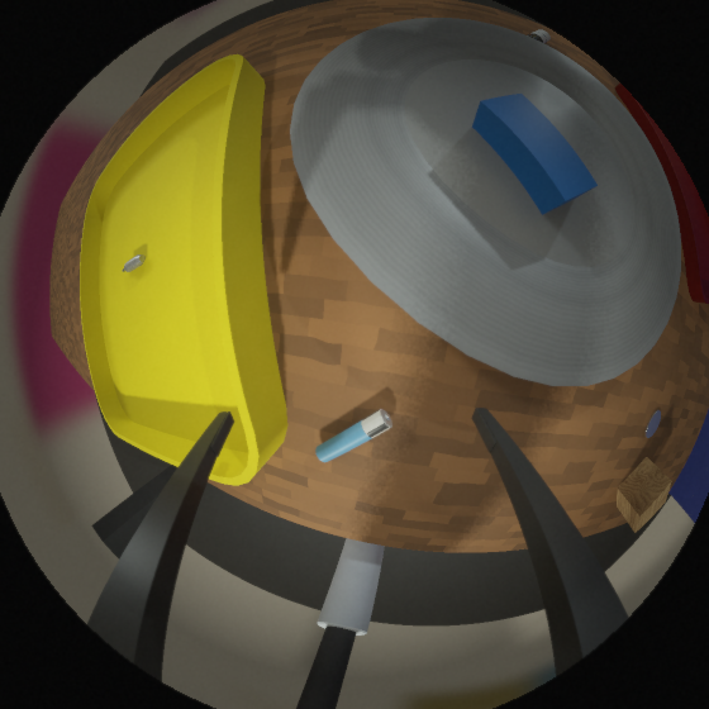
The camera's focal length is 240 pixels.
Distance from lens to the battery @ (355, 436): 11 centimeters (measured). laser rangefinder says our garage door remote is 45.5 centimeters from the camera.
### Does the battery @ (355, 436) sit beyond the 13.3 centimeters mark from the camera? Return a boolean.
false

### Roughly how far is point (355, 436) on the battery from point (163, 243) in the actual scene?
18.7 centimeters

